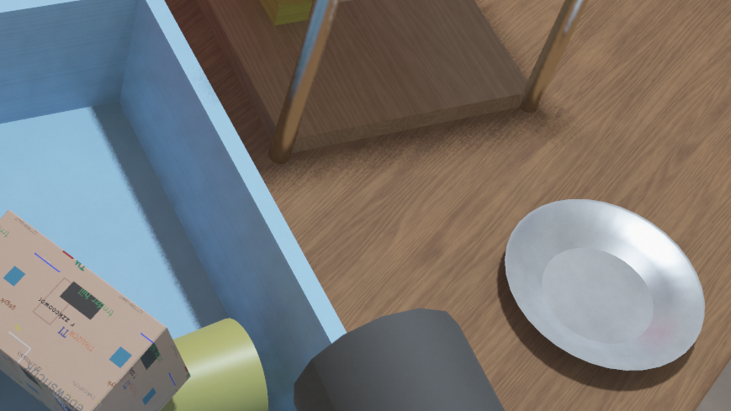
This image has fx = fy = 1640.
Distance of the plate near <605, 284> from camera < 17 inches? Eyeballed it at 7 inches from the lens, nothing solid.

Nope

